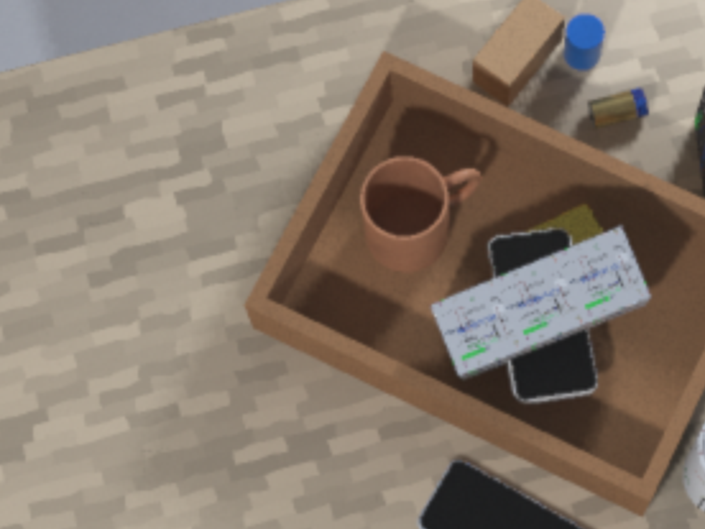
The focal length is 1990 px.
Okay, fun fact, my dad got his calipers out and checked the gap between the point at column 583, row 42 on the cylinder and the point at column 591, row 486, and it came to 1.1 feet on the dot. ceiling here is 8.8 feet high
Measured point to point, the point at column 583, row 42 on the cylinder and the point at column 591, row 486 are 1.1 feet apart.
